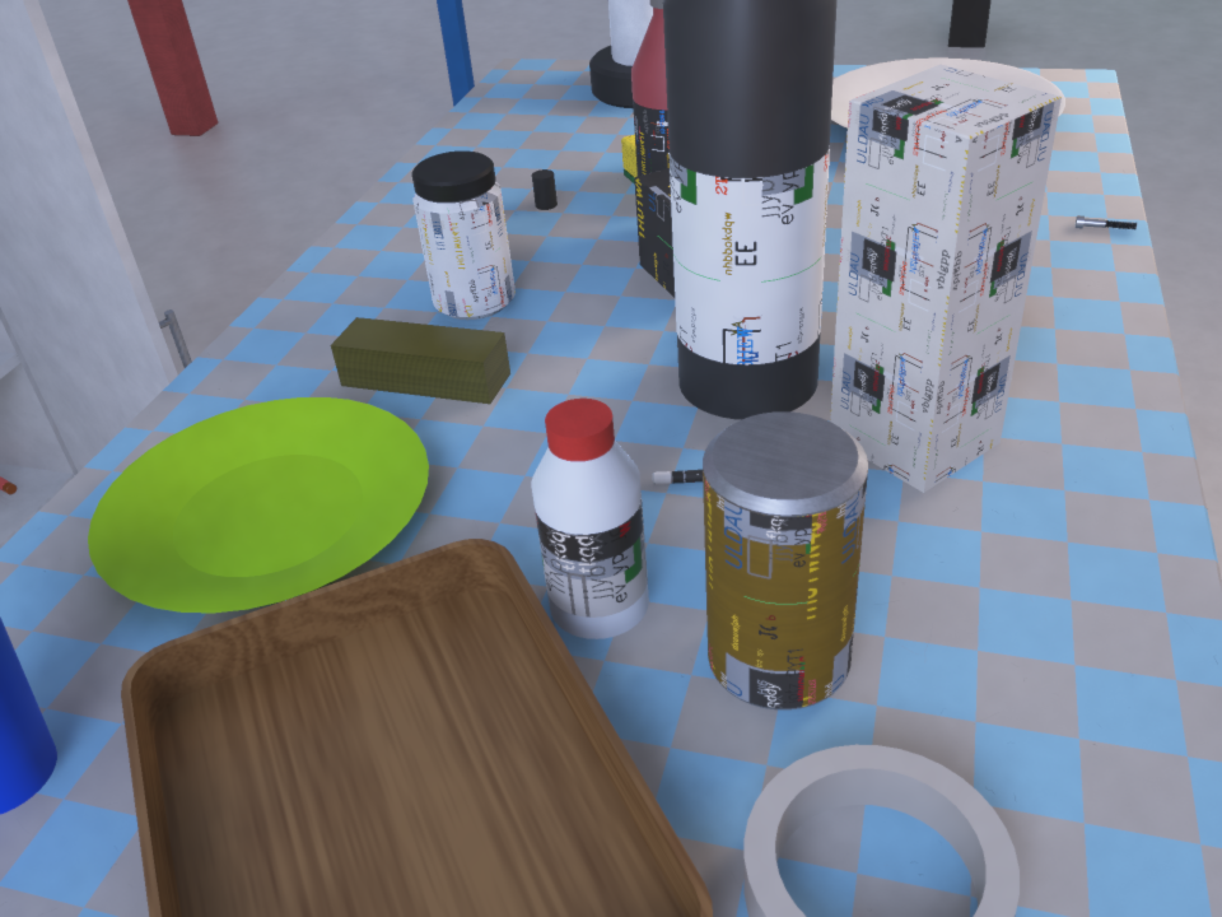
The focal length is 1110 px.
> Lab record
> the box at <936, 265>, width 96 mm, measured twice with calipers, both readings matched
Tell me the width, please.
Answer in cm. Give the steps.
Real span ≈ 9.6 cm, as given
There's nothing to calculate: the width is 9.6 cm.
